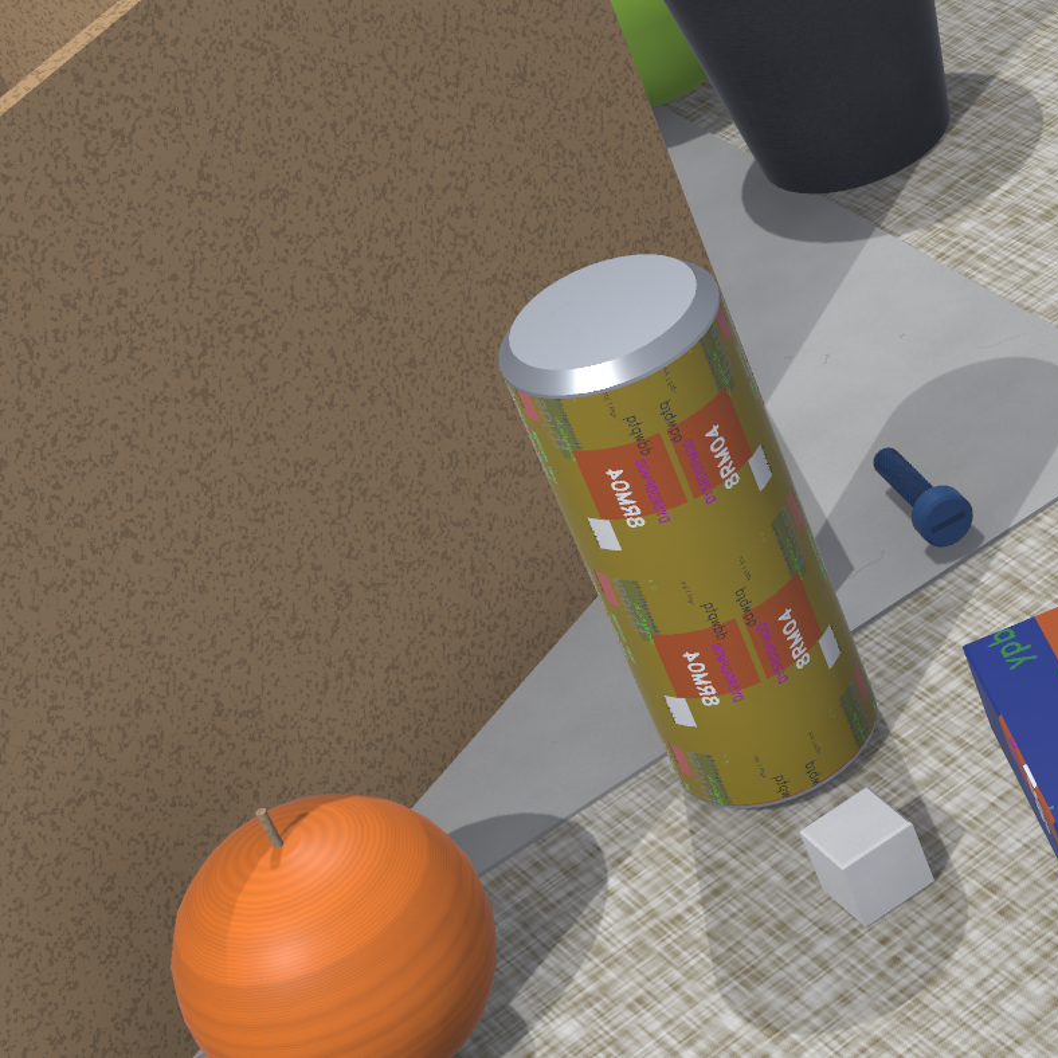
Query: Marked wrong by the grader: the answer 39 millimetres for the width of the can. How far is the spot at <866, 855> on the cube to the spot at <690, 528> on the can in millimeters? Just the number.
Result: 85
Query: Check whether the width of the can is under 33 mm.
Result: no
